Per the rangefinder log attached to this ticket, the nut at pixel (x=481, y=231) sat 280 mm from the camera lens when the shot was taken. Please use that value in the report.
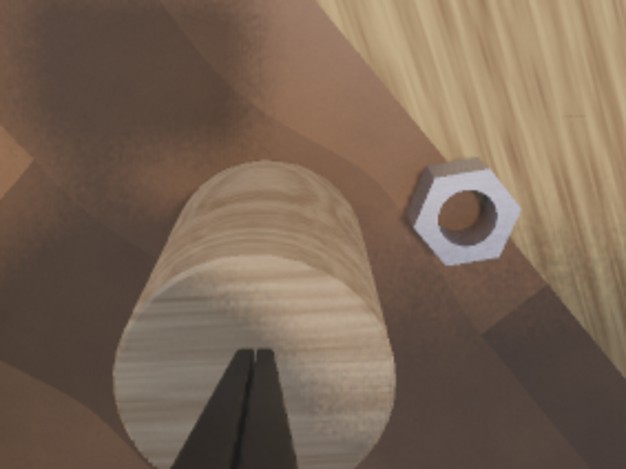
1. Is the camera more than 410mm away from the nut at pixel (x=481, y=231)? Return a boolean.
false
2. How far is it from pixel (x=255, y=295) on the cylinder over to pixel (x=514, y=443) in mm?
~189mm
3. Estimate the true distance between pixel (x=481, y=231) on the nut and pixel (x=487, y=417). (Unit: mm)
~91mm
